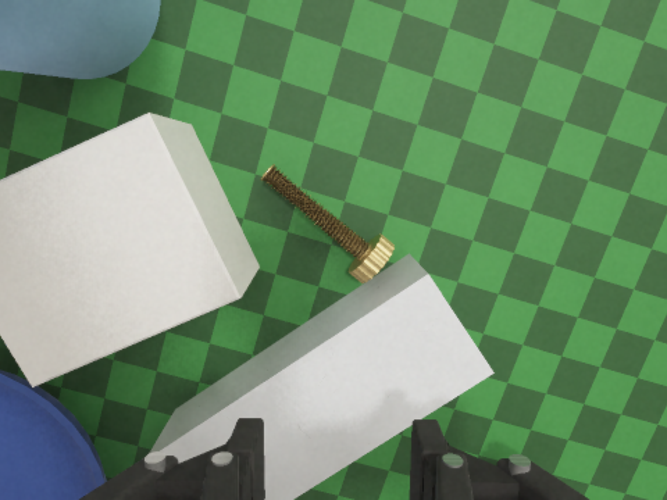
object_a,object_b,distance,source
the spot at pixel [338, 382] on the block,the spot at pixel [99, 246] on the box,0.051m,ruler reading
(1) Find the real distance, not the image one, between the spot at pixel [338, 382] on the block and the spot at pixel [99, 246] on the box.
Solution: 0.051m
